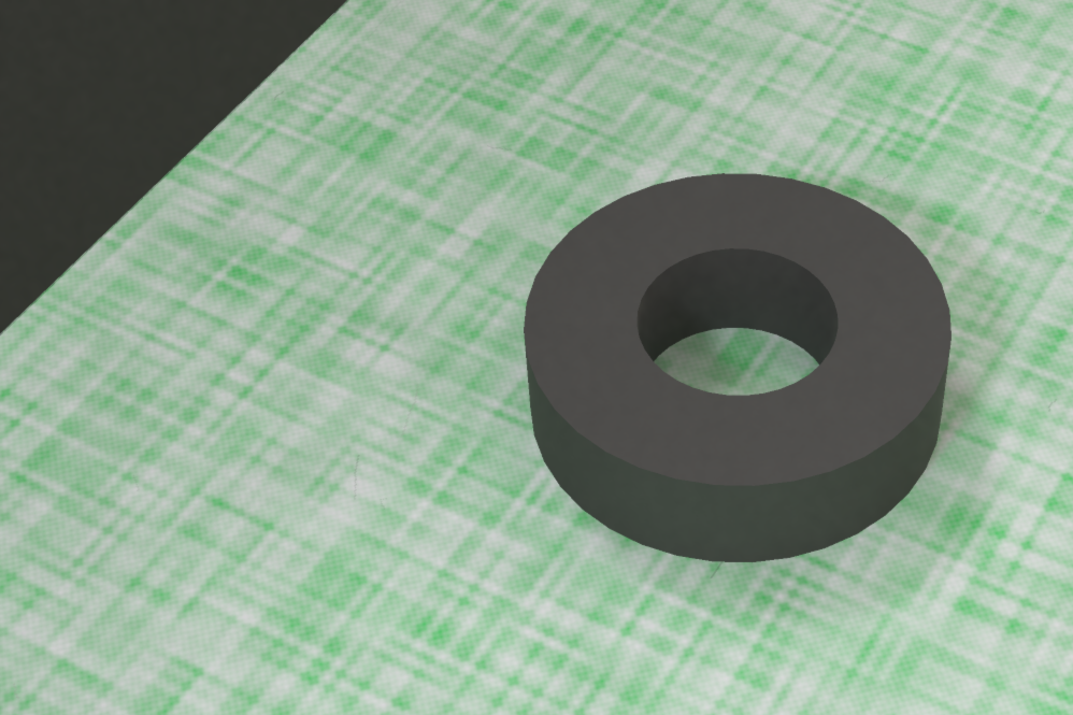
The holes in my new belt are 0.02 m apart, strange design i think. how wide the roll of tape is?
about 0.066 m

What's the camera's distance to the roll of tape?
about 0.335 m

